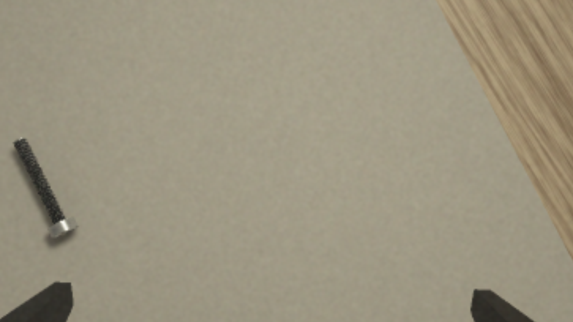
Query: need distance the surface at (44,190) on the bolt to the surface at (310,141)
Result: Approx. 9.9 cm
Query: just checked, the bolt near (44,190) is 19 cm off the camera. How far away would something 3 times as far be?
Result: 57 cm
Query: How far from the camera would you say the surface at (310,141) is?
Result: Approx. 22.1 cm
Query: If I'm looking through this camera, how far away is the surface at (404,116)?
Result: Approx. 23.2 cm
